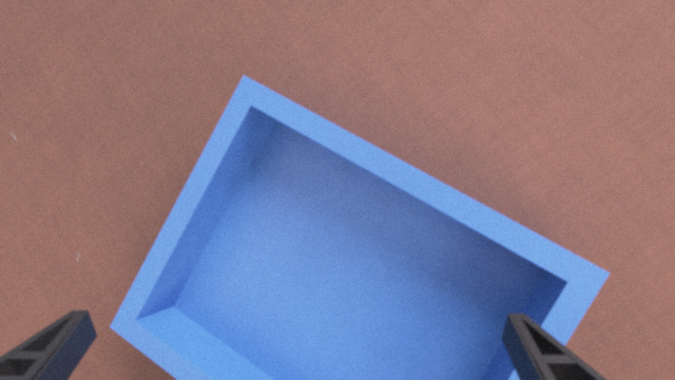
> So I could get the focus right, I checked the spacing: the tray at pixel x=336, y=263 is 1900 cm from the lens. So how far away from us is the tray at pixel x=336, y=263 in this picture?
It looks closer to 14.9 cm, so I'd double-check that 1900 cm.
